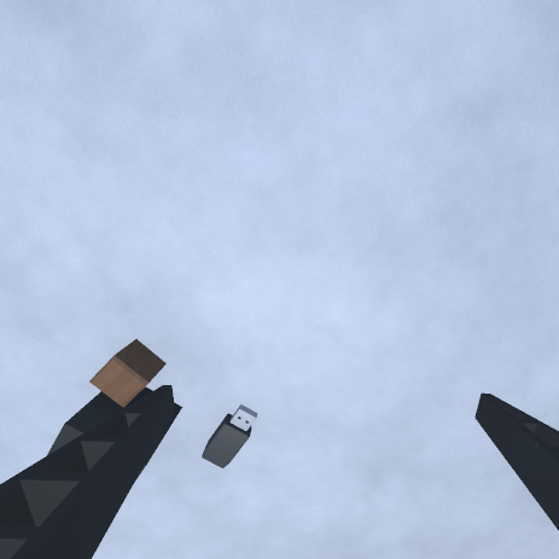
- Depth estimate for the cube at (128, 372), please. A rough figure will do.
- About 14 centimetres.
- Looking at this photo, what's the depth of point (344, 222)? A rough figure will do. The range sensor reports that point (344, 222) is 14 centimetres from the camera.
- 14 centimetres.
